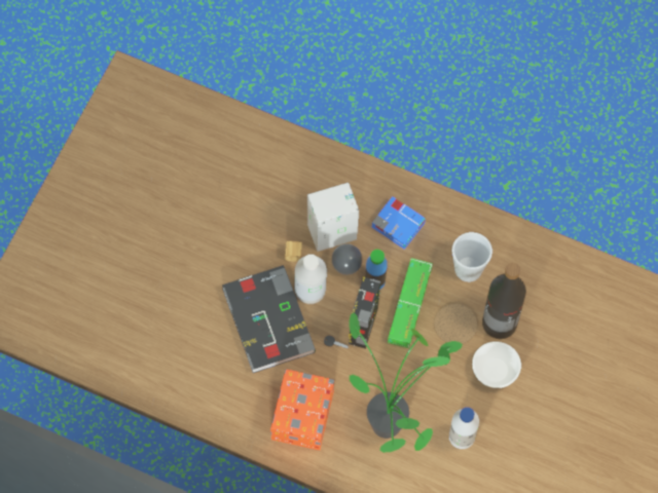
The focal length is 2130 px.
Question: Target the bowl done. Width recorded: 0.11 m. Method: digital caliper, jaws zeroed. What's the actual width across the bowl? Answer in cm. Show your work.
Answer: Actual size = 11.0 cm (as stated)
So the width is 11.0 cm.
